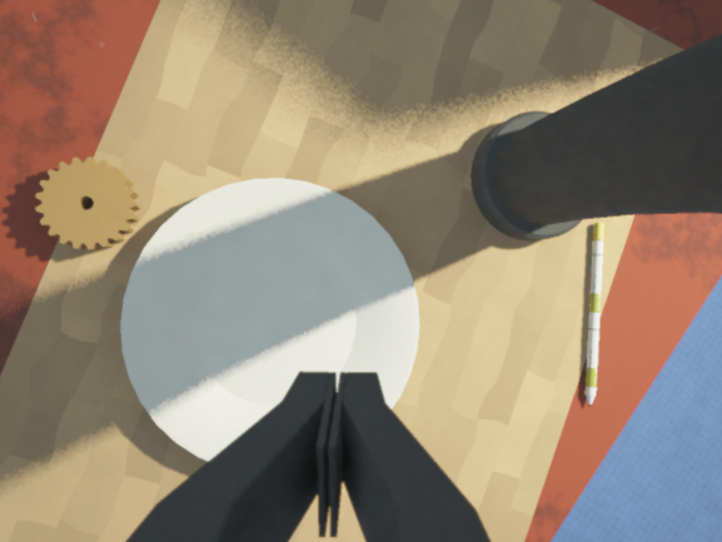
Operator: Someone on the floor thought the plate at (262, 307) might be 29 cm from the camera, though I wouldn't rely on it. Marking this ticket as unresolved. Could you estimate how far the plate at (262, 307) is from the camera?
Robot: I'd estimate 39.1 cm.
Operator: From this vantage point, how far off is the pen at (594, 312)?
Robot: Looks like 43.3 cm.
